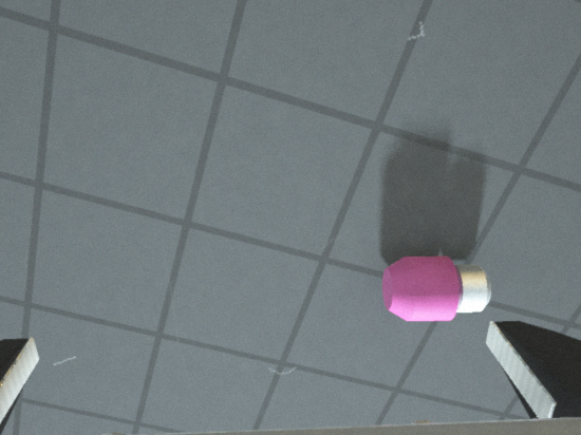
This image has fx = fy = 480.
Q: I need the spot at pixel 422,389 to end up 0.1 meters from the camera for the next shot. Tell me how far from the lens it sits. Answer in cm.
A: 22.2 centimeters
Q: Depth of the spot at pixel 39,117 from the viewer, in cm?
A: 16.3 centimeters
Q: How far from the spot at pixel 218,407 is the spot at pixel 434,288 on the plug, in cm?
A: 11.7 centimeters
